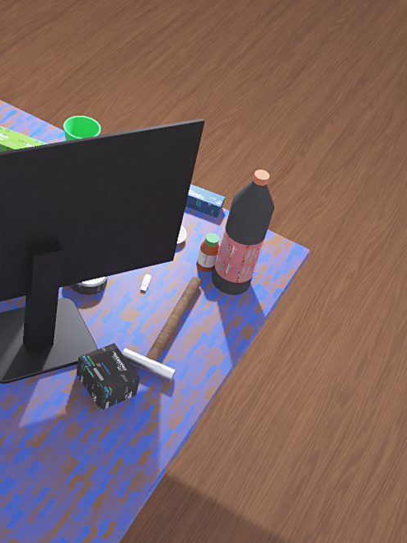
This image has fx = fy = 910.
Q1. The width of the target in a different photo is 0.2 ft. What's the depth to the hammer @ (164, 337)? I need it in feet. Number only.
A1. 6.1

